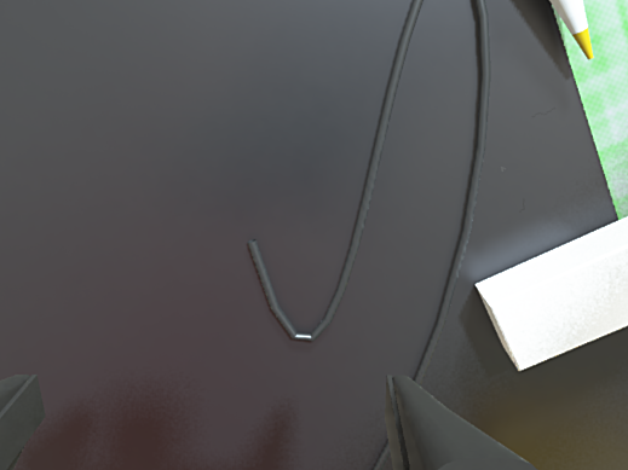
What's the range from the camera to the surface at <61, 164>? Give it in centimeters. 21.2
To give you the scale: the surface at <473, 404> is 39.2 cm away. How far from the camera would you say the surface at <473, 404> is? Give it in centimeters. 39.2
